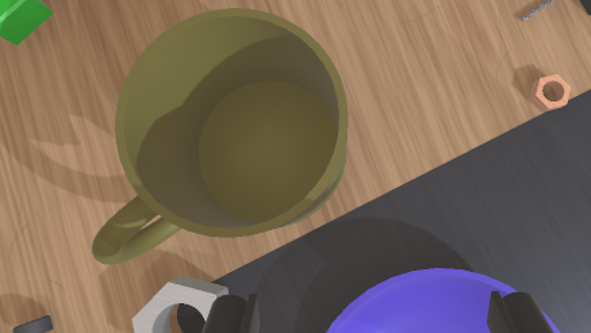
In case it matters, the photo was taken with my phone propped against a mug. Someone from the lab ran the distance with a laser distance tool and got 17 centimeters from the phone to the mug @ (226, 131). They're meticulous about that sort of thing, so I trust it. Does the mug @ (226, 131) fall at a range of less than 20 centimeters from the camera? yes
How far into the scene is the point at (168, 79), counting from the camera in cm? That's 13 centimeters.
